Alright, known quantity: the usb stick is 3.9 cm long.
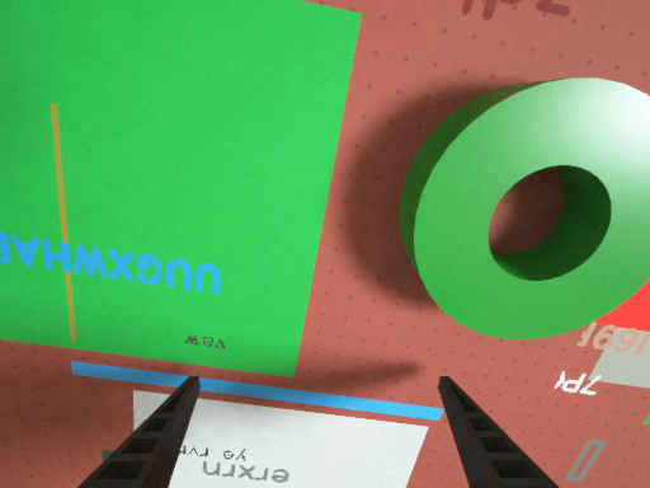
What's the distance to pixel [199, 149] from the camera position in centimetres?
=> 10.5
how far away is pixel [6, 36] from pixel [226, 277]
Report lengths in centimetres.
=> 8.6
